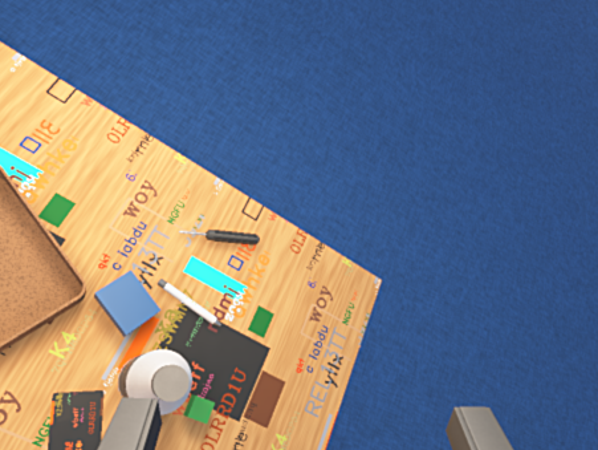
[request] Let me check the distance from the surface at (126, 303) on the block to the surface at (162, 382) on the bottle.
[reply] 17.7 cm
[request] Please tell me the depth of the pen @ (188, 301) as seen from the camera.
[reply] 54.9 cm
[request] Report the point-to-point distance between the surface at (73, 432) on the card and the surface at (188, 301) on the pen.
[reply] 19.4 cm
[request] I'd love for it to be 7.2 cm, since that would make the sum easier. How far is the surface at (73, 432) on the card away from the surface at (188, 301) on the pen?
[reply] 19.4 cm
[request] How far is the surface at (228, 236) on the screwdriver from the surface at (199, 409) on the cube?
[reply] 22.8 cm
